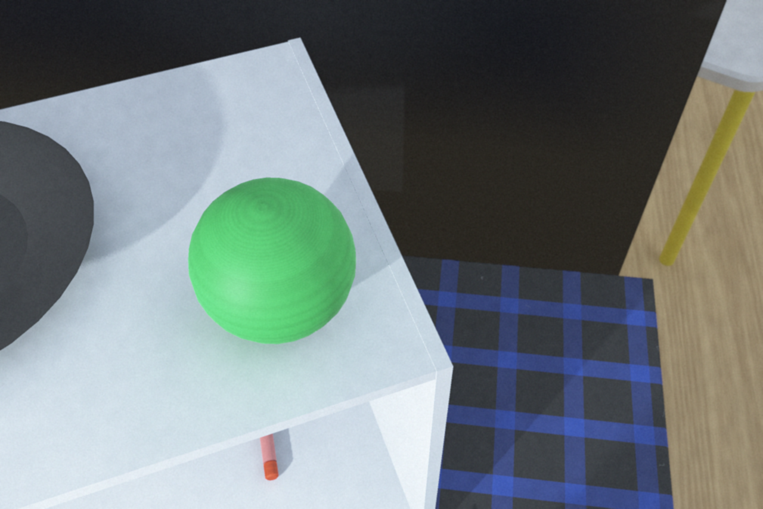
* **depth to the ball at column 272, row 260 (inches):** 11.6
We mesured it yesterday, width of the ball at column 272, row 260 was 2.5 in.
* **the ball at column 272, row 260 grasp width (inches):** 2.5
